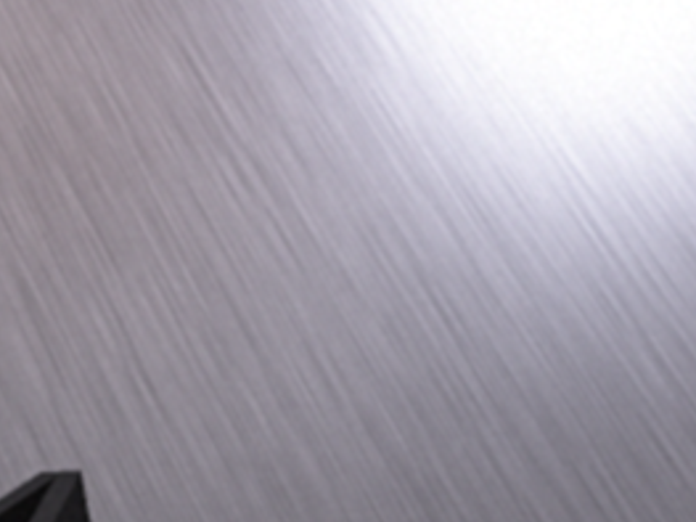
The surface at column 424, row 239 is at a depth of 8.1 inches.
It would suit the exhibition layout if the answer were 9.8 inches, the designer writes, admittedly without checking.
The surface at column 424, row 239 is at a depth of 8.1 inches.
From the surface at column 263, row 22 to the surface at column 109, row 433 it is 2.1 inches.
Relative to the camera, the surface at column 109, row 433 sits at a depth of 7.9 inches.
